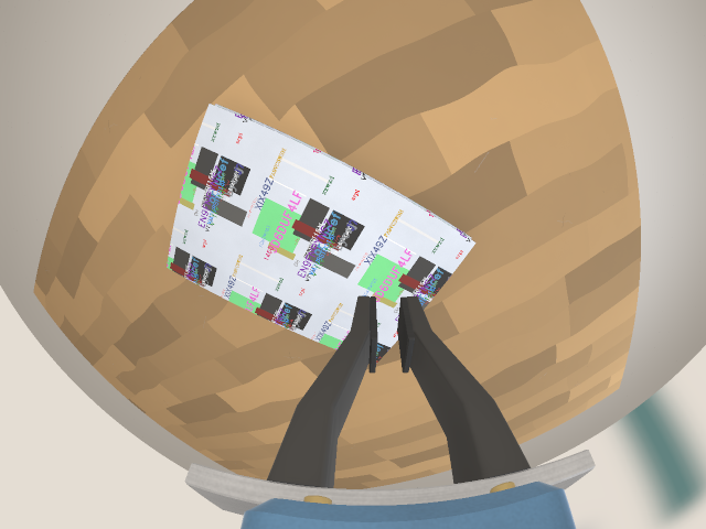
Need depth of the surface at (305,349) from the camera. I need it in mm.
284 mm
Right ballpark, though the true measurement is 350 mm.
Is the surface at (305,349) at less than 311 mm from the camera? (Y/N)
N
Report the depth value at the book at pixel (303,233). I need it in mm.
260 mm
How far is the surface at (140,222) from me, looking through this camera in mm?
272 mm
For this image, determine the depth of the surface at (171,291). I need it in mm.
317 mm
